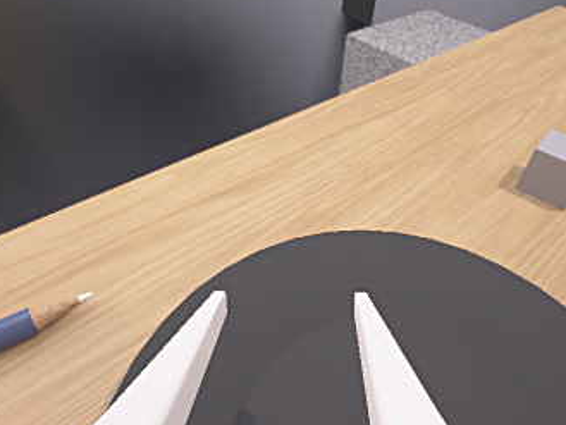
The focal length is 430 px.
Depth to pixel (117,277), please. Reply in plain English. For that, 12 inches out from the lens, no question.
It's 12 inches away.
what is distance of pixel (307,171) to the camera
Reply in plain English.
The depth is 15.7 inches.
